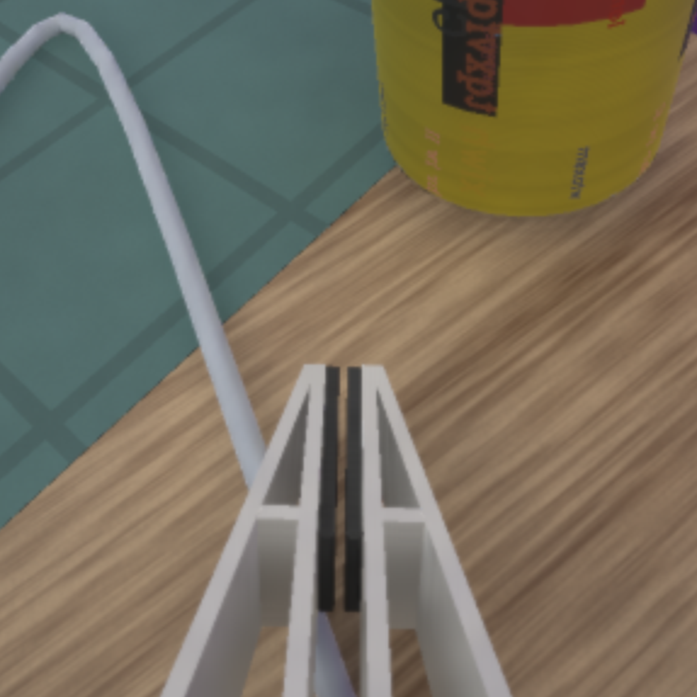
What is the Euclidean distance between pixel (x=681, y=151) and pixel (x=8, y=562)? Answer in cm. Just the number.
13.5
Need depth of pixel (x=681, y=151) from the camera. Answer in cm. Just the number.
15.1
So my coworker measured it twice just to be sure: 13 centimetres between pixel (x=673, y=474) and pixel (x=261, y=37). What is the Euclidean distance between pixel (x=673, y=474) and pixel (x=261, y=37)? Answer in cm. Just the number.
13
